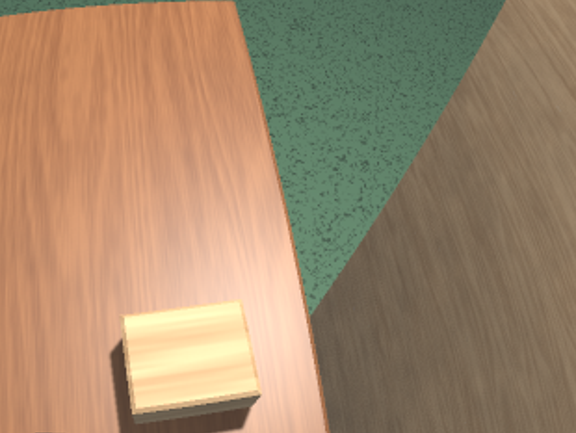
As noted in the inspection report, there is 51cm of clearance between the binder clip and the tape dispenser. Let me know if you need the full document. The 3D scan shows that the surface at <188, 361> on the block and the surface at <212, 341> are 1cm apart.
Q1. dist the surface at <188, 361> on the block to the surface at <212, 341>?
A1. 1cm

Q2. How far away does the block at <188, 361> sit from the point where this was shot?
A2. 15.3cm

